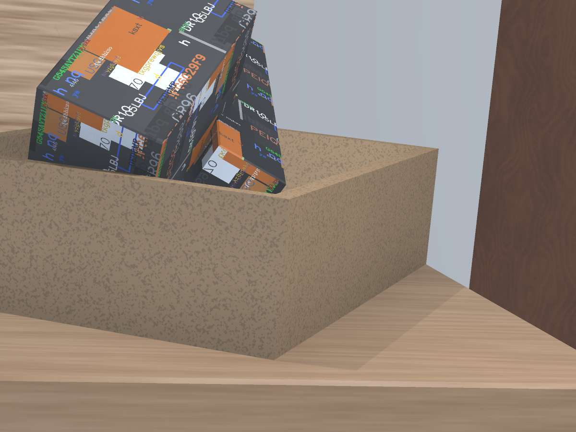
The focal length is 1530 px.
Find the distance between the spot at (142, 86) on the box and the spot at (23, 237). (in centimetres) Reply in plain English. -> Somewhere around 9.3cm.
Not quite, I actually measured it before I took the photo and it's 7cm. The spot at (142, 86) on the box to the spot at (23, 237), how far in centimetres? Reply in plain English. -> It comes to 7cm.
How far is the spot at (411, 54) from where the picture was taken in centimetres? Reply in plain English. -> The depth is 370cm.
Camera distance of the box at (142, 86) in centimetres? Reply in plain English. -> The depth is 55.6cm.
